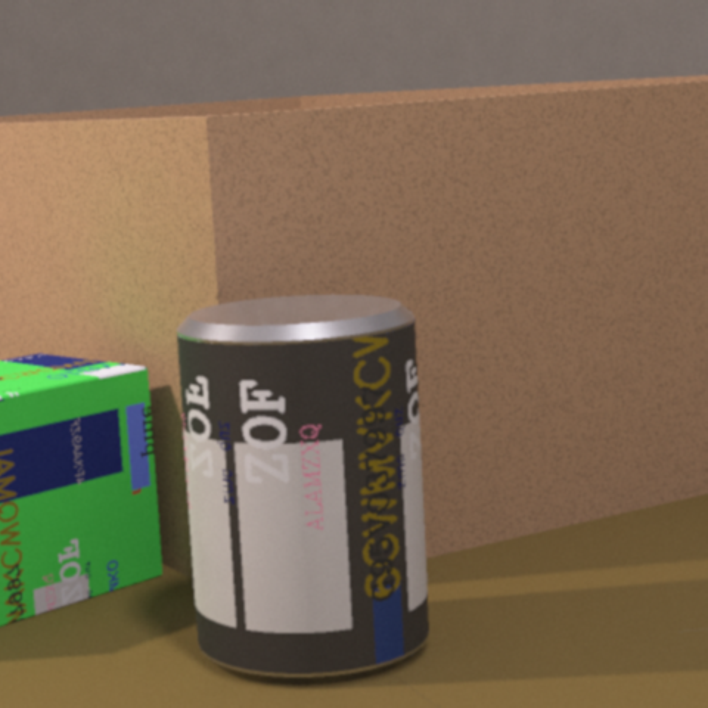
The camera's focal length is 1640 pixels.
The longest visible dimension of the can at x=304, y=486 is 4.8 inches.
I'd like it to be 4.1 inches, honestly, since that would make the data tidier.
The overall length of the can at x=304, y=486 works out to 4.8 inches.
